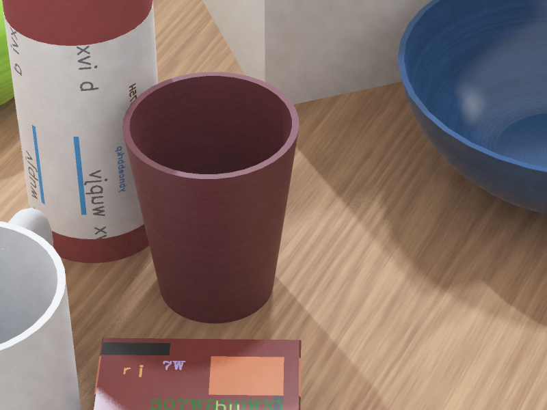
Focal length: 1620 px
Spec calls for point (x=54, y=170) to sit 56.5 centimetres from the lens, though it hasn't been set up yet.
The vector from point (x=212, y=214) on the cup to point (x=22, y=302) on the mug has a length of 8.7 centimetres.
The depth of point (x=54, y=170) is 71.9 centimetres.
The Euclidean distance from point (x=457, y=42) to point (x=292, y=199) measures 12.4 centimetres.
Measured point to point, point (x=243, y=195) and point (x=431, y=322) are 11.5 centimetres apart.
